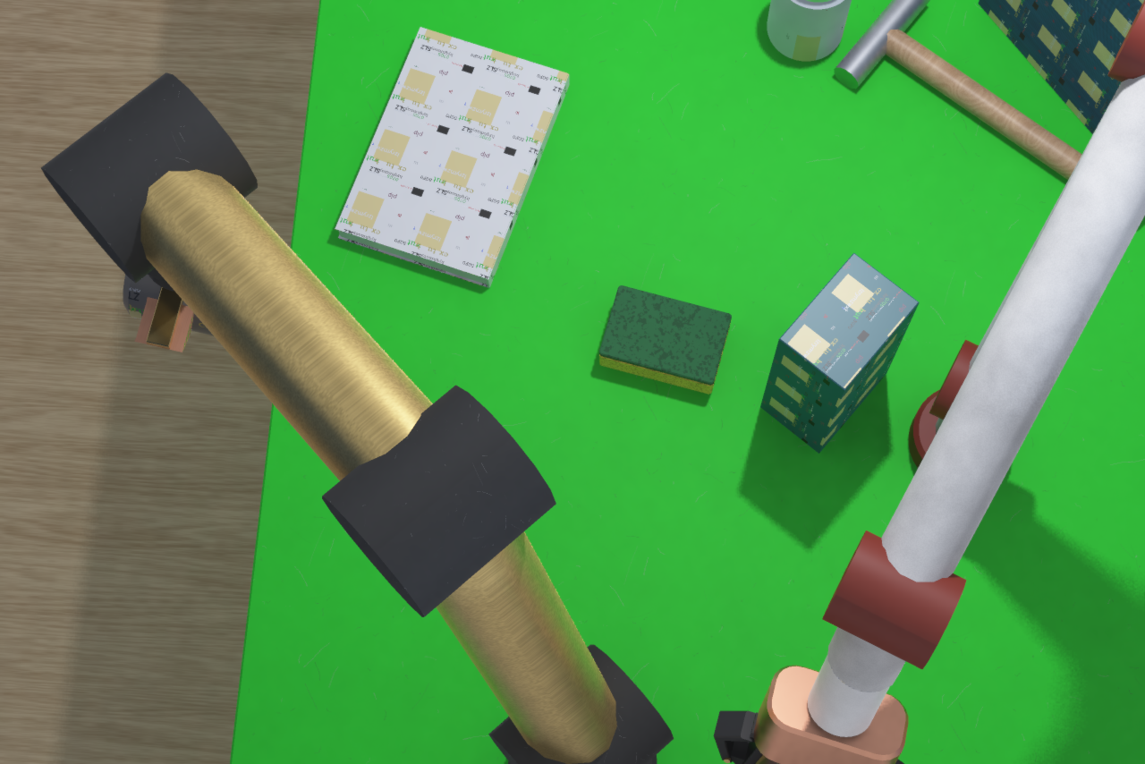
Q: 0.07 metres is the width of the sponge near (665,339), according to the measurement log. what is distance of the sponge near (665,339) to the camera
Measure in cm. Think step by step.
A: Actual size ≈ 7.0 cm (given)
Edge pixels: (654, 378), (675, 299)
Size in the image = √((675 - 654)² + (378 - 299)²) = 82 px
Focal length ≈ 1920 px
Depth = focal length · actual size / size in the image = 1920 · 7.0 / 82 = 163.9 cm
